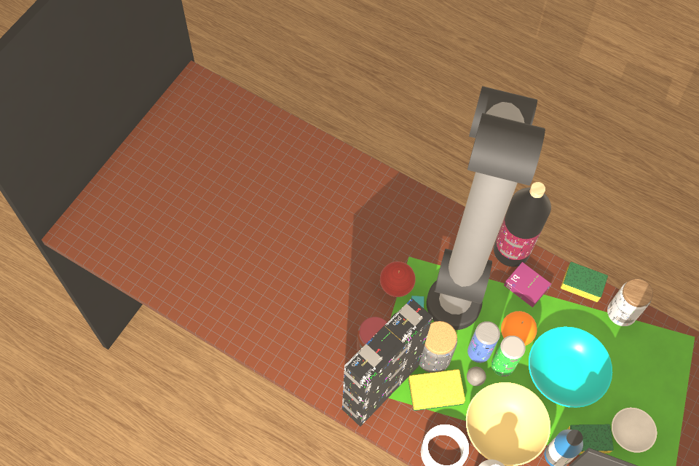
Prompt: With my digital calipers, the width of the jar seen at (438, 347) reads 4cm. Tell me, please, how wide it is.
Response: 4cm

